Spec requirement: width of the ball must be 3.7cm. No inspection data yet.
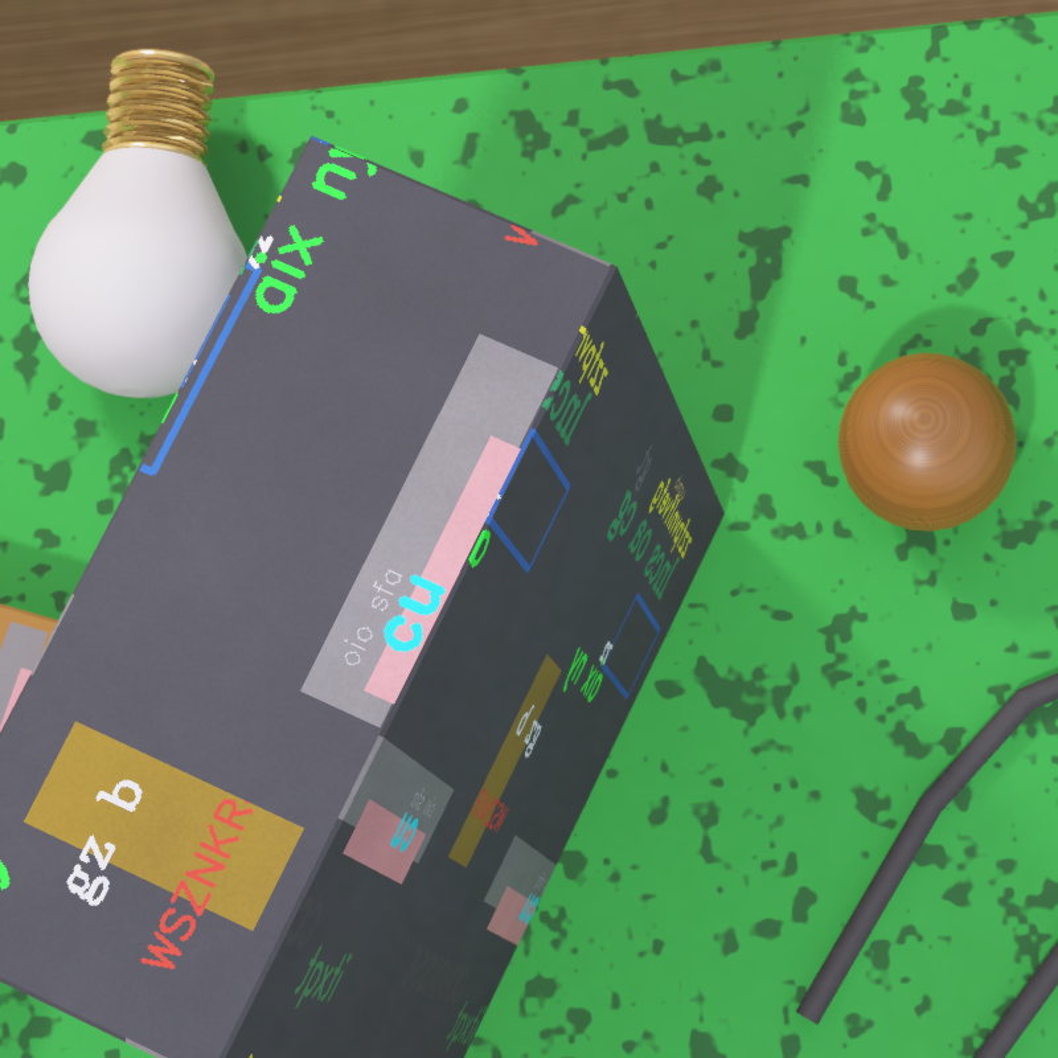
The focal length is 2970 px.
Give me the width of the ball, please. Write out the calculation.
Distance ≈ 70.2 cm
Endpoints: (839, 442), (1015, 442)
Span in the image = 1015 − 839 = 176 px
Physical span = distance × span in the image / focal length = 70.2 × 176 / 2970 = 4.2 cm
